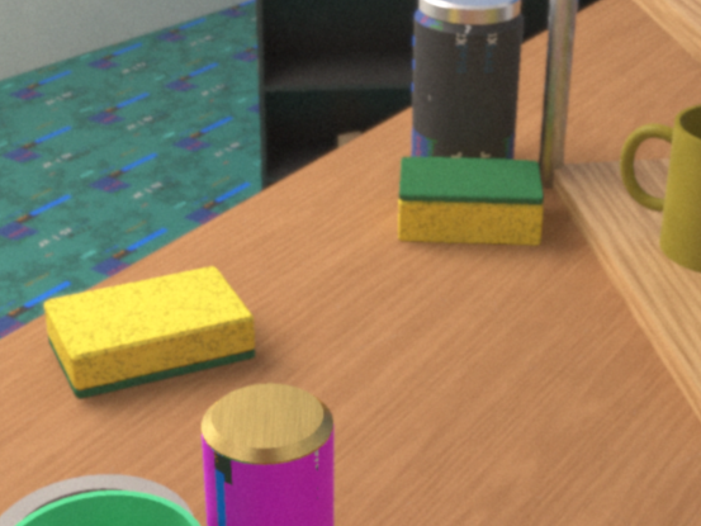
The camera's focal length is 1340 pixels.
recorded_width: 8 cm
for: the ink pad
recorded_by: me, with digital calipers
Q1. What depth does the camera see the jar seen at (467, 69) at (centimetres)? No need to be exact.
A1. 99

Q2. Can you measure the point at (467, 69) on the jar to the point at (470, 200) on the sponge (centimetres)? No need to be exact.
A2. 11

